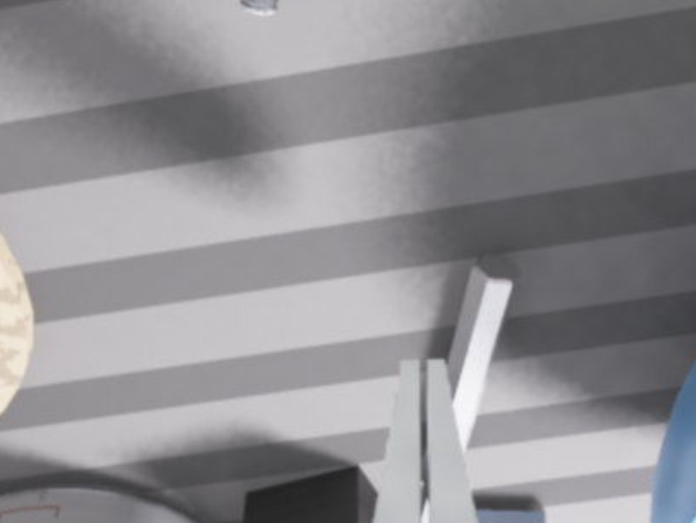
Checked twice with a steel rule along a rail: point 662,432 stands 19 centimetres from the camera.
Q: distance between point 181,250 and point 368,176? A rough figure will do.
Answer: Straight line: 4 centimetres.
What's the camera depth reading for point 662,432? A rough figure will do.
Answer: The depth is 19 centimetres.
